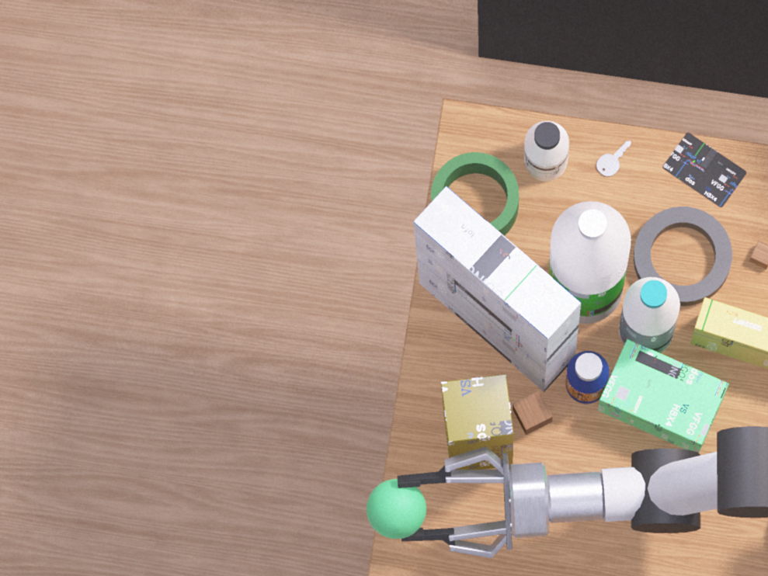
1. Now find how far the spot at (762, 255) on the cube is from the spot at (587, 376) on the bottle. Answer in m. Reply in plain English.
0.27 m or so.
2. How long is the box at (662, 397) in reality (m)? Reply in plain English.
I'd put the box at (662, 397) at 0.13 m.
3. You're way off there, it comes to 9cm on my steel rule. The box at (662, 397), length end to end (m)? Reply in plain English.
0.09 m end to end.
